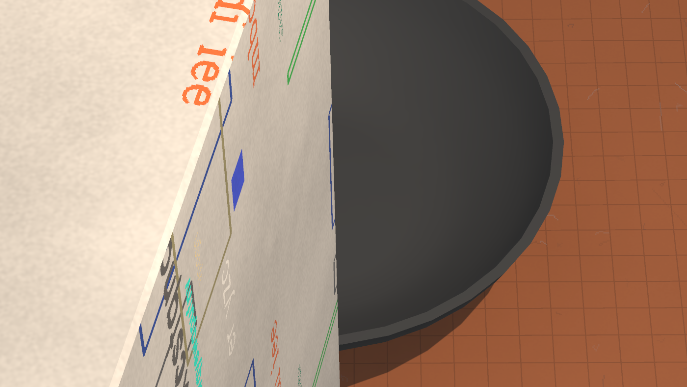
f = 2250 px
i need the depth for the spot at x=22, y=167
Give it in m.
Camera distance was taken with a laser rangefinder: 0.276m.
I'll go with the given 0.276m.

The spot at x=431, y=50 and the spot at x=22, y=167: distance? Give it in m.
It comes to 0.395m.

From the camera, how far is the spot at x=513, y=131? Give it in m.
0.642m from the camera.

